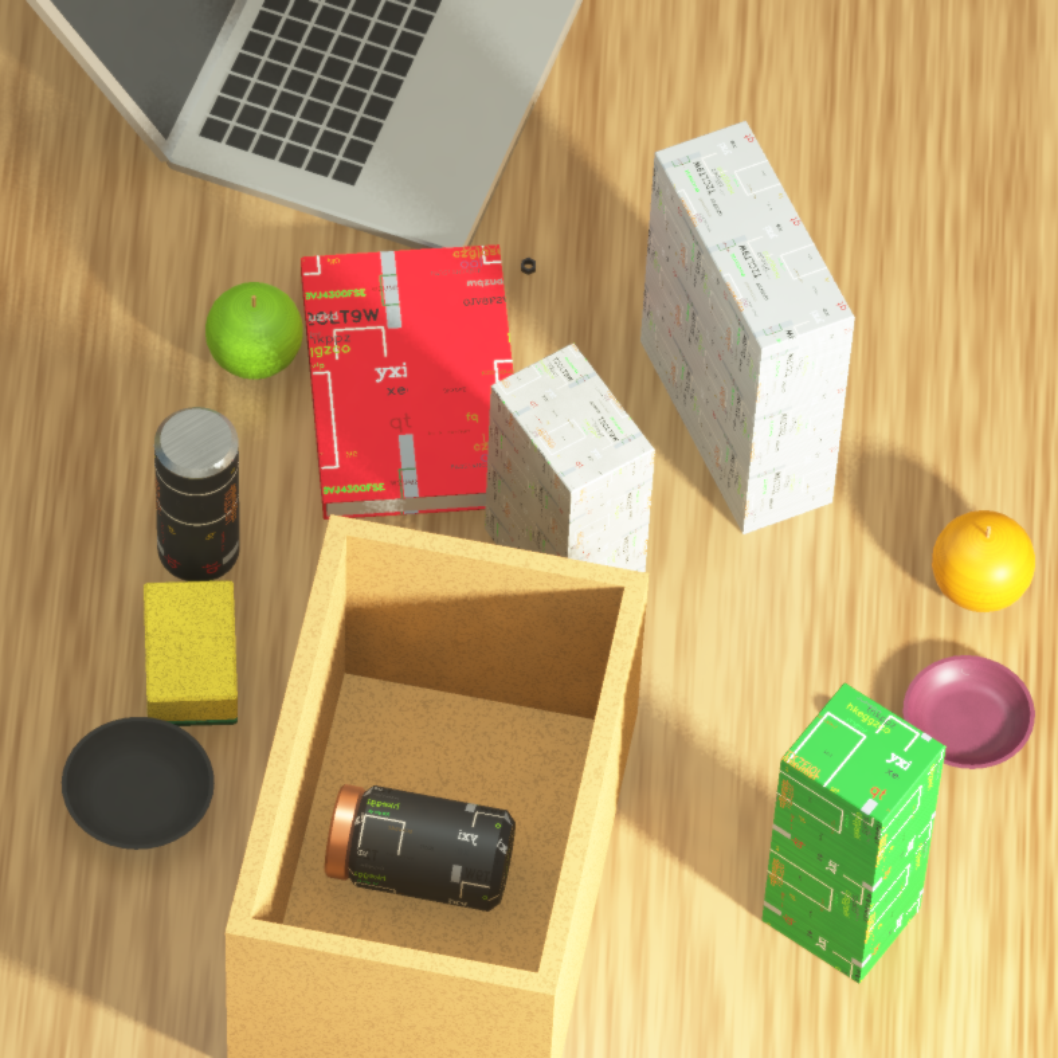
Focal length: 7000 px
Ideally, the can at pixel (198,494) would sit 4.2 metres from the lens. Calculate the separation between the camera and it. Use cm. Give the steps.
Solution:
Real size ≈ 5.2 cm
Edge pixels: (156, 494), (238, 493)
Size in pixels = sqrt((238 - 156)^2 + (494 - 493)^2) = 82 px
Distance from the camera = focal length * real size / size in pixels = 7000 * 5.2 / 82 = 443.9 cm
